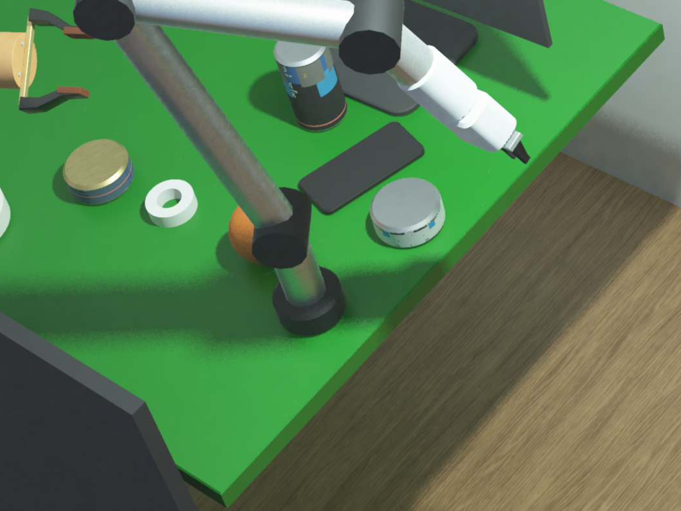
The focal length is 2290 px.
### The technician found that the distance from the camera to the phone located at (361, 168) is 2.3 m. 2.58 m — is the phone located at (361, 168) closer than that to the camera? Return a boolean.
true

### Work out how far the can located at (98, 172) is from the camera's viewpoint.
approximately 2.35 m

